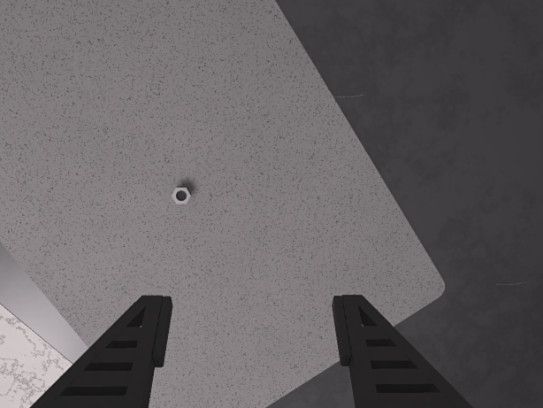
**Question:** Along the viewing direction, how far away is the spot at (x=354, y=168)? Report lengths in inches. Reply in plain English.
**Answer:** That's 14.9 inches.

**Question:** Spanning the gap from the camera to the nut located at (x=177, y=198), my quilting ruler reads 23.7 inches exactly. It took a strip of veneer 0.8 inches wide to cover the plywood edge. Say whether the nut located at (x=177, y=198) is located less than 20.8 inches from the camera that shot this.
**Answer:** no

